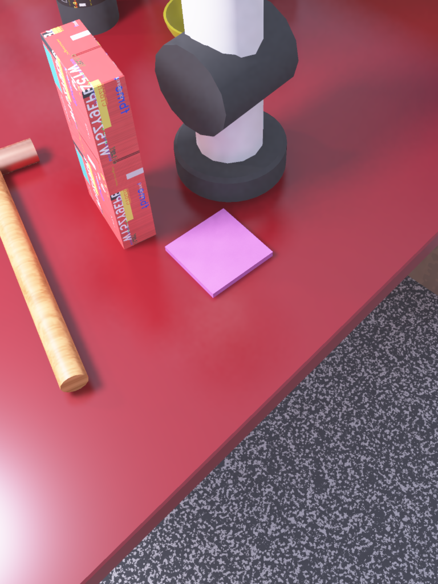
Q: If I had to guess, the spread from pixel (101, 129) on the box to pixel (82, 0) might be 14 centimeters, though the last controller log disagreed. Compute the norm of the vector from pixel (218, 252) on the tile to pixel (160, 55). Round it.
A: 19 centimeters
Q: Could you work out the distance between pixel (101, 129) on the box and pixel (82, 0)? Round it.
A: 37 centimeters
